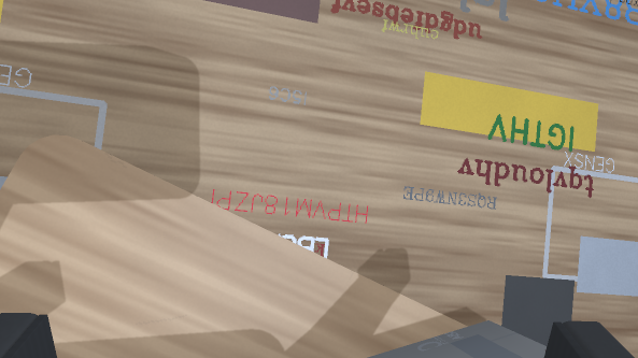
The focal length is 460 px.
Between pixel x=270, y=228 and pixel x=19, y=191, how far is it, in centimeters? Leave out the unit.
7.3

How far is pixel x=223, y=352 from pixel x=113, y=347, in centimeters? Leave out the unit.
3.2

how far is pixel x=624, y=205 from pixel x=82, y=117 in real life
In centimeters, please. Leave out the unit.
20

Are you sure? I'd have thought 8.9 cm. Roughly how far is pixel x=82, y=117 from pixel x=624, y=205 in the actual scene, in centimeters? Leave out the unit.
20

